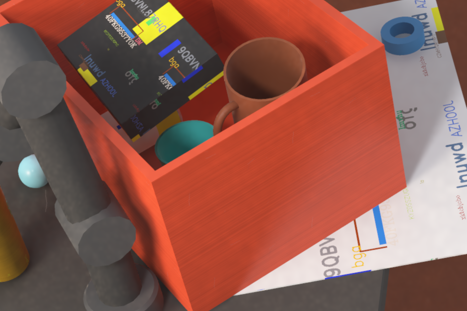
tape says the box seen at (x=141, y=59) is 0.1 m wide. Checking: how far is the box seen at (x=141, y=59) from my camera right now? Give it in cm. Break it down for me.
True size ≈ 10.0 cm, as given
Edge pixels: (94, 94), (188, 23)
Size in the image = √((188 - 94)² + (94 - 23)²) = 118 px
Focal length ≈ 1500 px
Distance from the camera = focal length × true size / size in the image = 1500 × 10.0 / 118 = 127.1 cm
